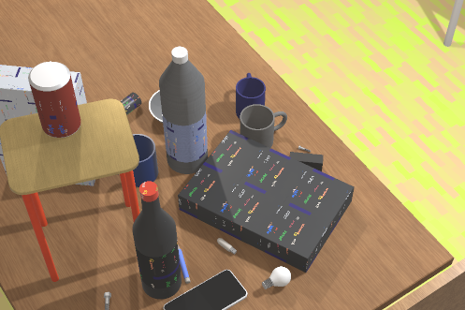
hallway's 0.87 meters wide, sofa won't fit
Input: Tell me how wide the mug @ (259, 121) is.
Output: Approx. 0.09 meters.
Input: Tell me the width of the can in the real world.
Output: Approx. 0.06 meters.
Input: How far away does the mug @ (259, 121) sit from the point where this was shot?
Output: Approx. 1.8 meters.
